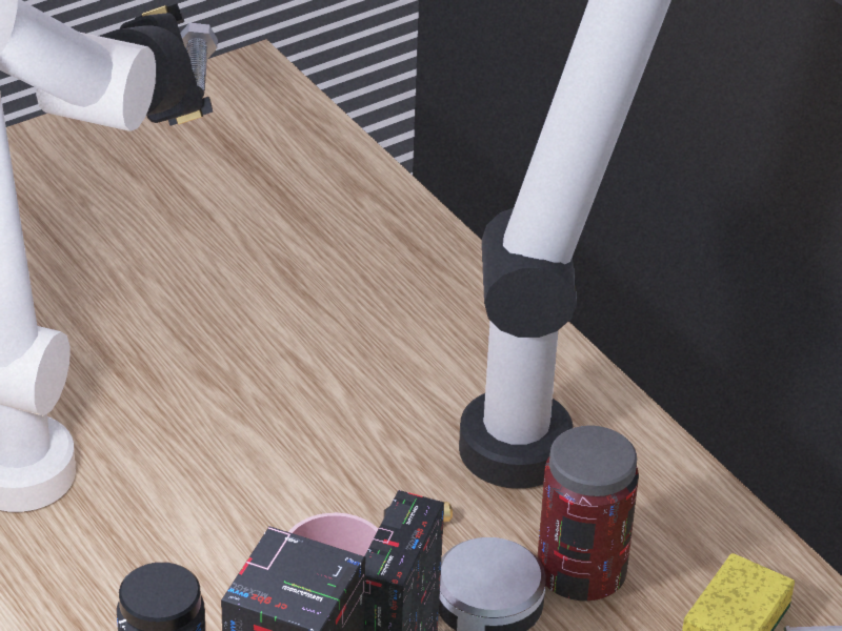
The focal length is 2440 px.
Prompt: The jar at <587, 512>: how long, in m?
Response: 0.14 metres.

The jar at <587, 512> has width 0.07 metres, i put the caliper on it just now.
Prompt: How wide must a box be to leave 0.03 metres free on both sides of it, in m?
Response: 0.13 metres.

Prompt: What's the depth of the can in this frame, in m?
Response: 1.88 metres.

